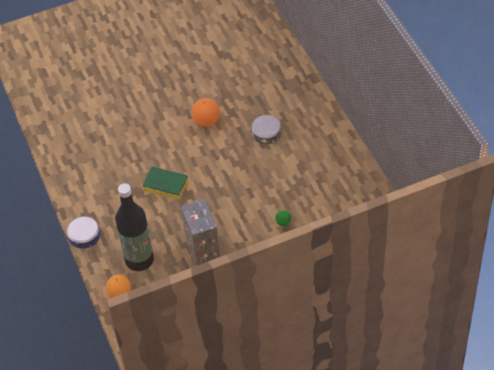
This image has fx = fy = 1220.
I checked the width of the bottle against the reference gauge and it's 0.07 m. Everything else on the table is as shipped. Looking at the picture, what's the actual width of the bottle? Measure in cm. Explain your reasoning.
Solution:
Real size = 7.0 cm (your figure)
Answer: 7.0 cm
